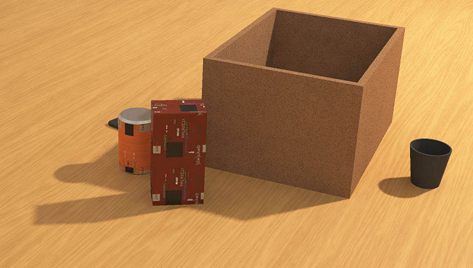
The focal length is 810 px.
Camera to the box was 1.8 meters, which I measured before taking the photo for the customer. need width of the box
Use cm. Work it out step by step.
Depth ~ 180.0 cm (as stated)
Edge pixels: (151, 152), (205, 152)
Apparent size = 205 - 151 = 54 px
Real size = depth * apparent size / focal length = 180.0 * 54 / 810 = 12.0 cm
